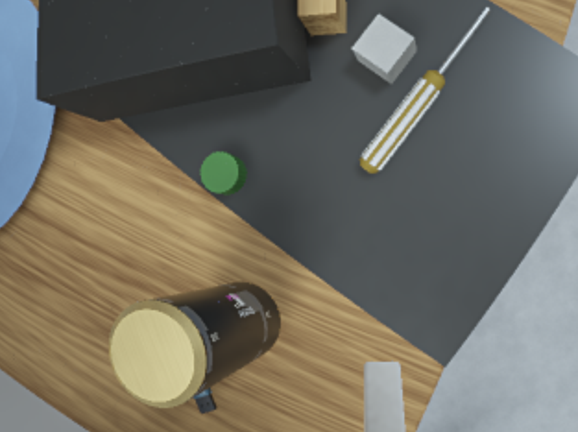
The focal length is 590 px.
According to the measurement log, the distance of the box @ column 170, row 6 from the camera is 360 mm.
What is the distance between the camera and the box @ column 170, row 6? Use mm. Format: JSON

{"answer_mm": 360}

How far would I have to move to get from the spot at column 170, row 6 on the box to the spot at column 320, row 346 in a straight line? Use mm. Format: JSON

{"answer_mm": 253}

